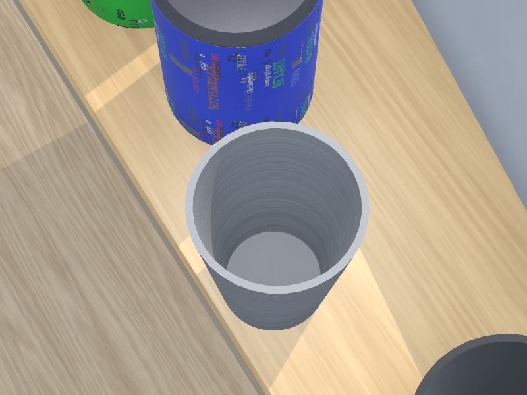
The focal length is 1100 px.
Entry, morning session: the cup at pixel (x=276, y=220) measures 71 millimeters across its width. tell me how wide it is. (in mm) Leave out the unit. 71
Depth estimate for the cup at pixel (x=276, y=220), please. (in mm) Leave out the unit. 508
